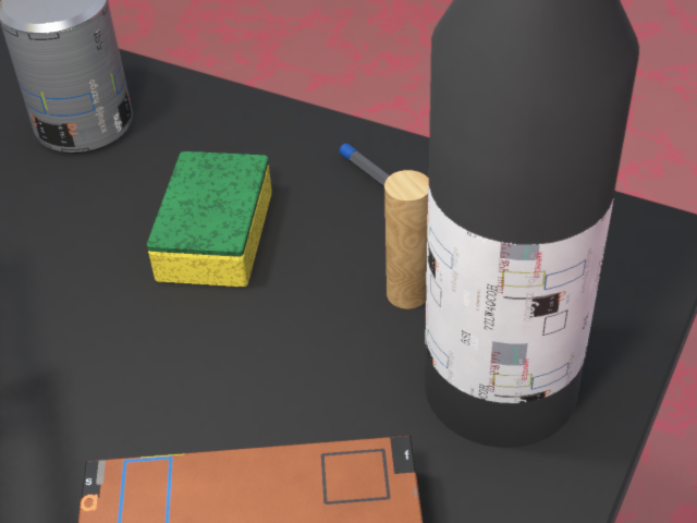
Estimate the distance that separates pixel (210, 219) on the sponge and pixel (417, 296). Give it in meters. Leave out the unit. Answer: 0.14
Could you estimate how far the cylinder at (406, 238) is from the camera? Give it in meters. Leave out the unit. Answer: 0.627
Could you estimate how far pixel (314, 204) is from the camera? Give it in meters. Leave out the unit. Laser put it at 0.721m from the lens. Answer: 0.721
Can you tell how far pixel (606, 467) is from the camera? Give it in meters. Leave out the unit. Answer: 0.565
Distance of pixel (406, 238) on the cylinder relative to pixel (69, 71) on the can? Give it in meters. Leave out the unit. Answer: 0.268
